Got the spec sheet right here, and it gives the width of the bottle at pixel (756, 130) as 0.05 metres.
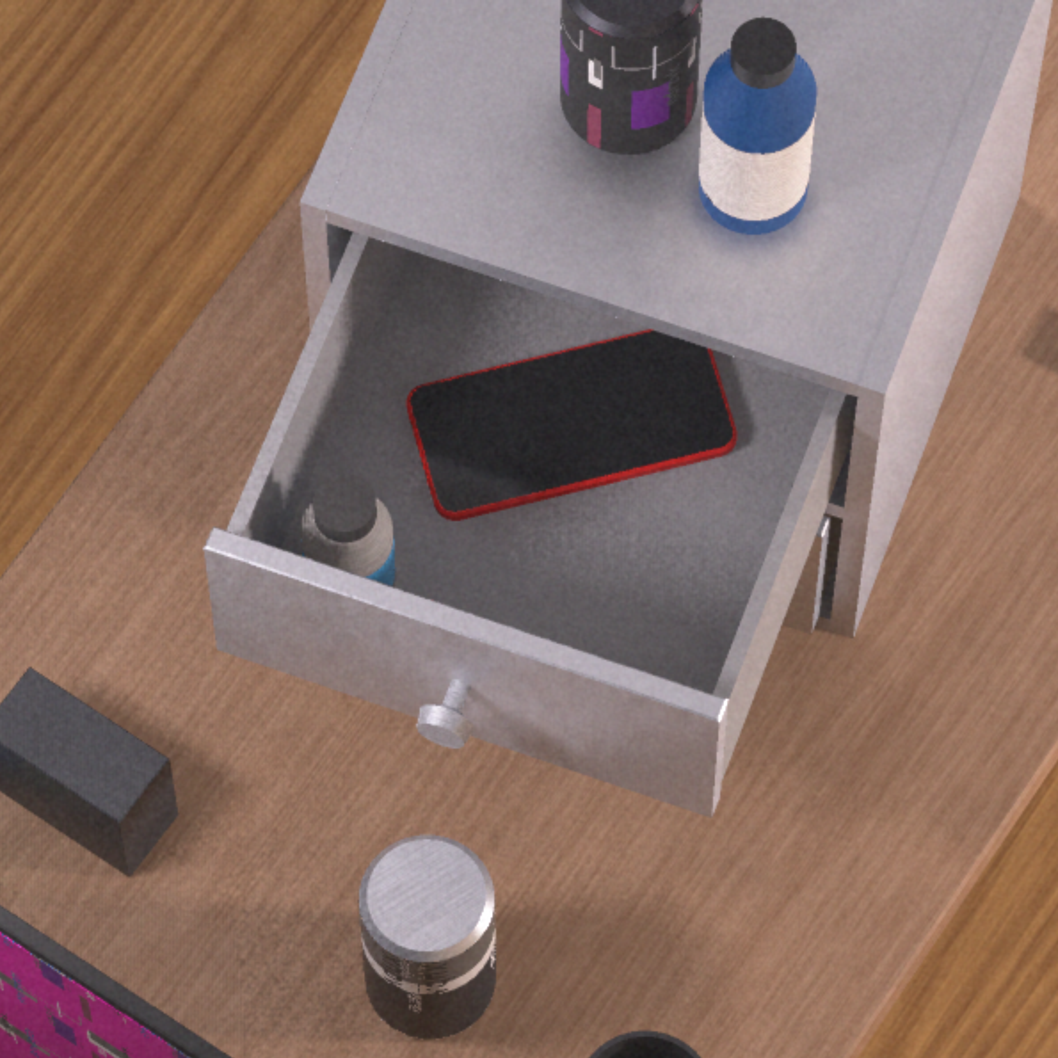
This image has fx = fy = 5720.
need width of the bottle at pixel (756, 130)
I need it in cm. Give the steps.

Real span ≈ 5.0 cm (from the question)
No estimate is needed, so the answer is 5.0 cm.
